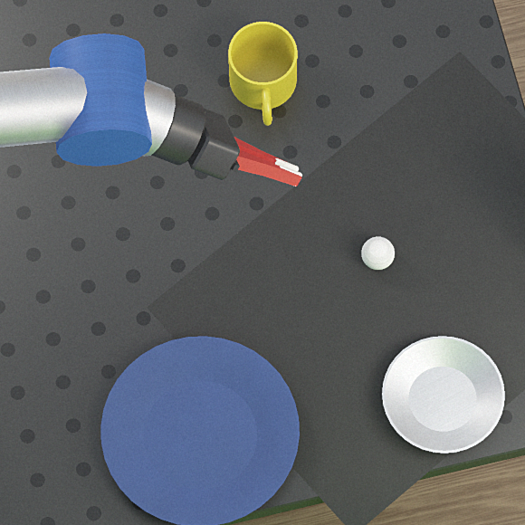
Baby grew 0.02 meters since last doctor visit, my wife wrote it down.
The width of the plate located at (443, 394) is 0.14 meters.
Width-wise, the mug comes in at 0.08 meters.
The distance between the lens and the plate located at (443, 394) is 3.69 meters.
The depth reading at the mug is 3.83 meters.
